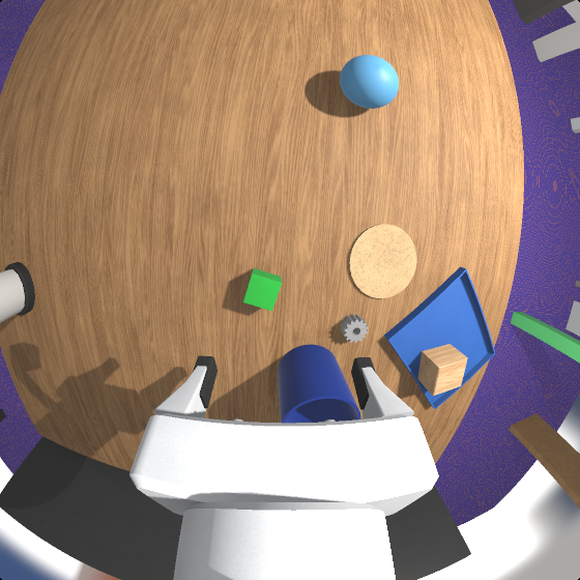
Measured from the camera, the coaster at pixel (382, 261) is 29.3 centimetres away.
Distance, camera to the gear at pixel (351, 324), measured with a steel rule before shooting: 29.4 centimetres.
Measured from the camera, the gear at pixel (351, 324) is 29.4 centimetres away.
